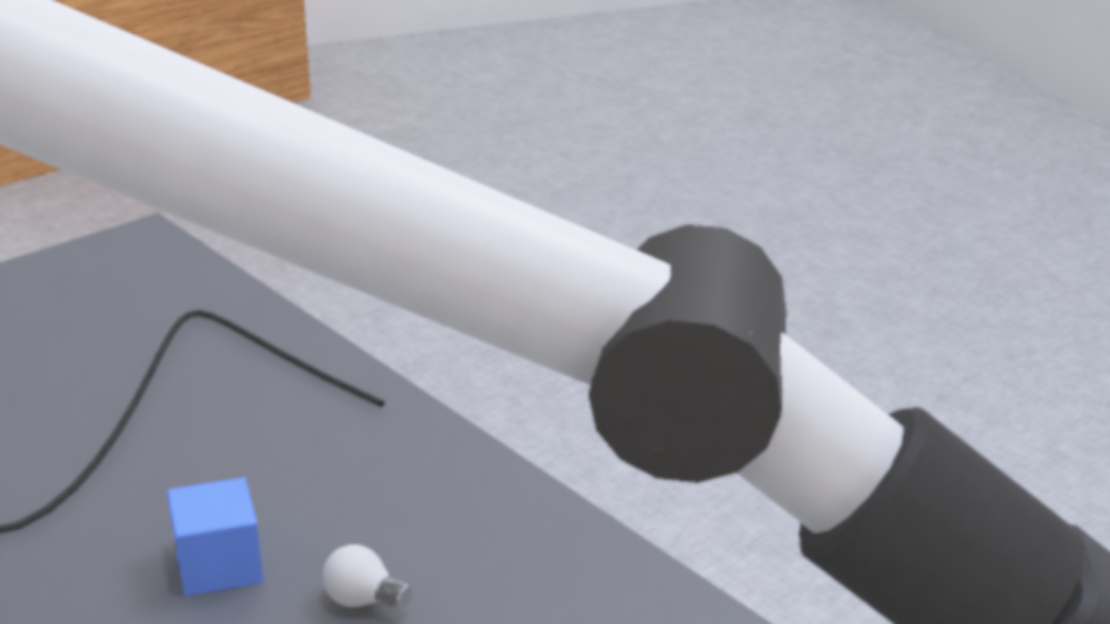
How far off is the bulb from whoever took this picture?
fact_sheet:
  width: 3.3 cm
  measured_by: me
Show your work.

Real size = 3.3 cm (from the question)
Edges: (331, 554), (383, 604)
Size in the image = √((383 − 331)² + (604 − 554)²) = 72 px
Focal length ≈ 1430 px
Distance = focal length × real size / size in the image = 1430 × 3.3 / 72 = 65.5 cm
